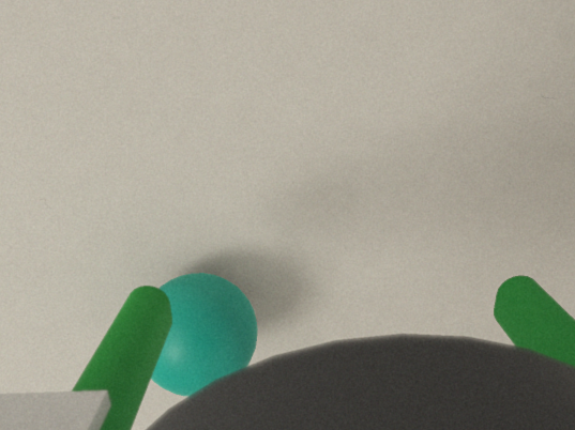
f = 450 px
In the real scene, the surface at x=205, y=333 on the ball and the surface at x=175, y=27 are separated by 86mm, point to point.
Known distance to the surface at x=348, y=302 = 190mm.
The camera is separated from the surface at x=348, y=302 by 190mm.
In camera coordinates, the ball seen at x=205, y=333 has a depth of 134mm.
